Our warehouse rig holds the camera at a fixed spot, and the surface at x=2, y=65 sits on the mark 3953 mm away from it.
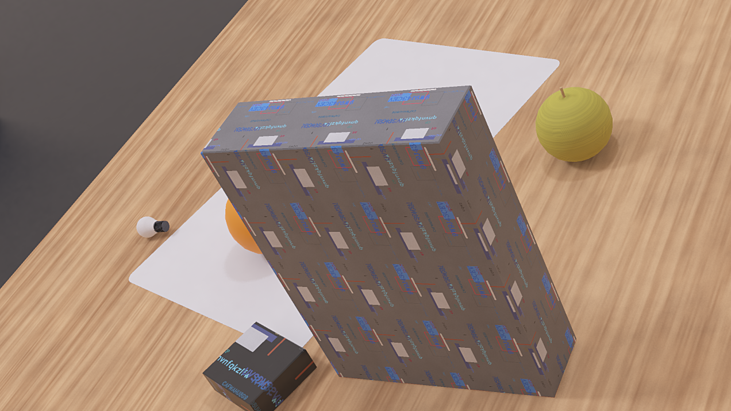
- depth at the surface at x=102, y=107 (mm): 3358
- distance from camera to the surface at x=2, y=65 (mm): 3953
